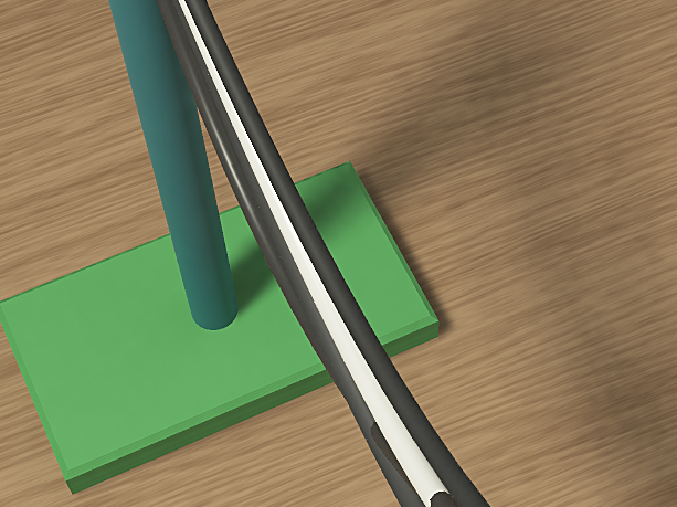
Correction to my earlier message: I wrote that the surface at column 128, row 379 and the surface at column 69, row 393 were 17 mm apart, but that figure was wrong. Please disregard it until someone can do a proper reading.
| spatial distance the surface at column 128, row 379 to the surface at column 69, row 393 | 19 mm |
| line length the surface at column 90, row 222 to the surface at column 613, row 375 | 182 mm |
